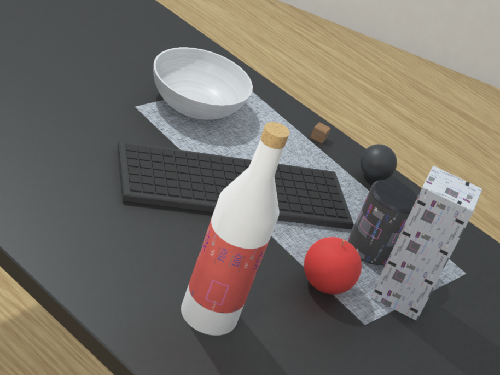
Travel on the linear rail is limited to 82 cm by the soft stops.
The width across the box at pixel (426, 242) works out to 7 cm.
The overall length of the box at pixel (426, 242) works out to 21 cm.
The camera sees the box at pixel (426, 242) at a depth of 142 cm.
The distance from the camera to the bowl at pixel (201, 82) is 182 cm.
